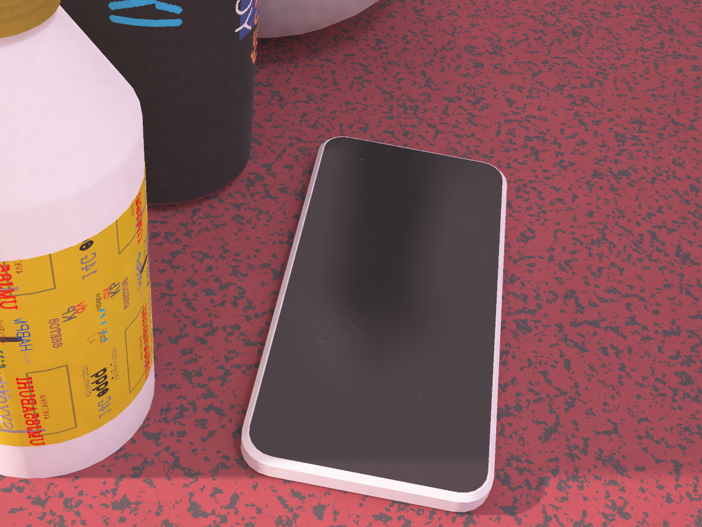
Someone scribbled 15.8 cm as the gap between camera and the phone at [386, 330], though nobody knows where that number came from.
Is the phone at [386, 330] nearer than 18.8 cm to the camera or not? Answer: no
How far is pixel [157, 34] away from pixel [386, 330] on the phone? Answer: 10.9 cm
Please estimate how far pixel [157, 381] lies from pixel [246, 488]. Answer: 4.3 cm
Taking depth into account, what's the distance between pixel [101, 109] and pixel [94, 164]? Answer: 1.1 cm
